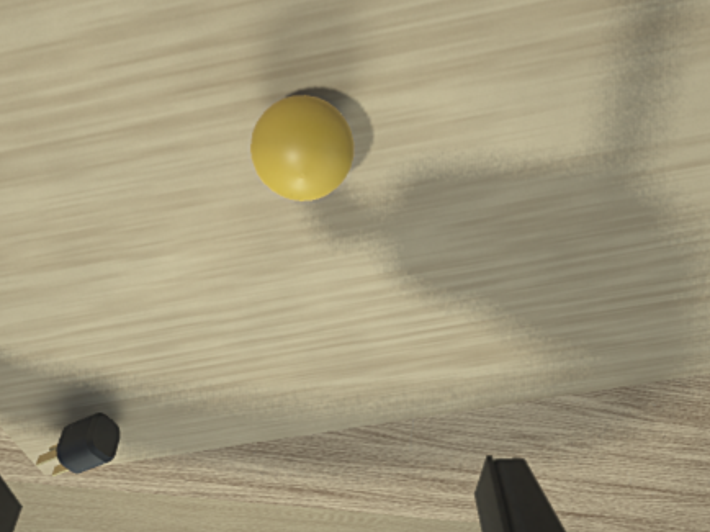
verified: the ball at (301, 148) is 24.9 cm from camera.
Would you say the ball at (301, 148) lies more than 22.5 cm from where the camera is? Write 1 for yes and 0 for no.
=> 1
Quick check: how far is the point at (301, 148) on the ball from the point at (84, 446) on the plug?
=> 26.4 cm.
